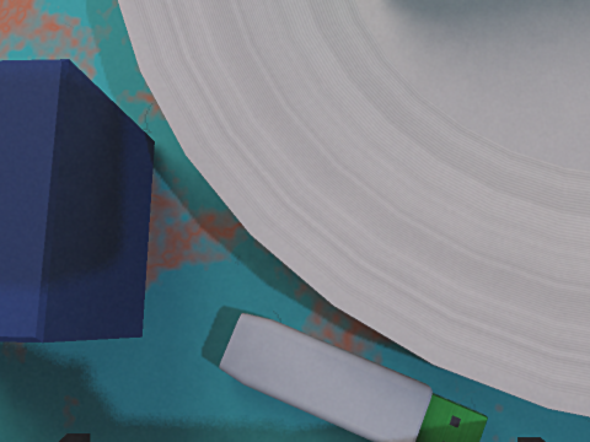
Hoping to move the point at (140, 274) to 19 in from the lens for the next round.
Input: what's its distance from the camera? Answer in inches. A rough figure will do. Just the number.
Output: 5
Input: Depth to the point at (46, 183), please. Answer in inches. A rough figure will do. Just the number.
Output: 4
